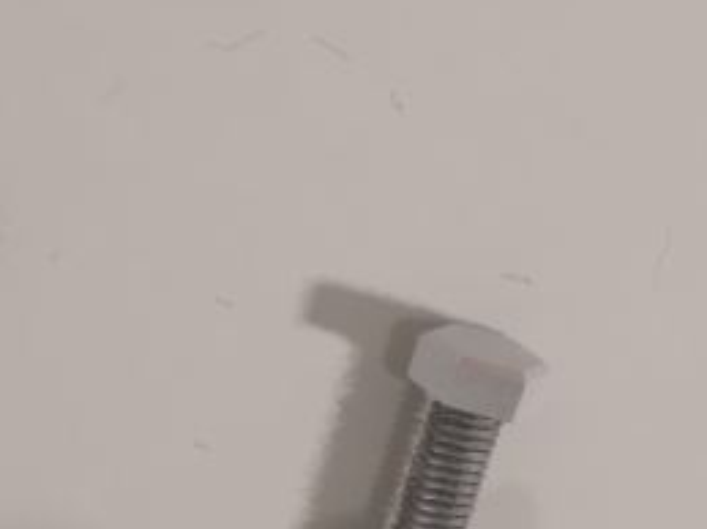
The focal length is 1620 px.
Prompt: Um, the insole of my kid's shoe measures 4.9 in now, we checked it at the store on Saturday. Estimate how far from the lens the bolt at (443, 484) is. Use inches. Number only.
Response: 8.3

